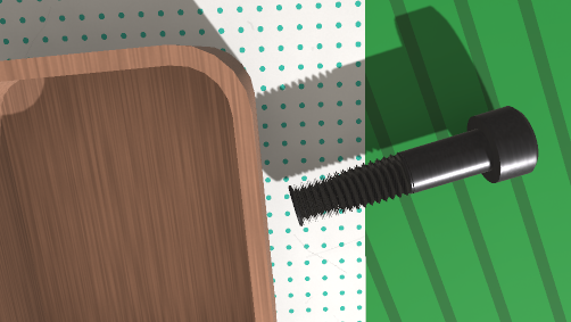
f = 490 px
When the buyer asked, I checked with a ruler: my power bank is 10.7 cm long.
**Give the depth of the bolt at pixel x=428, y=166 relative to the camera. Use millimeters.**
212 millimeters

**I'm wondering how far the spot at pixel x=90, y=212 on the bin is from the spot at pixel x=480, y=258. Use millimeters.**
193 millimeters

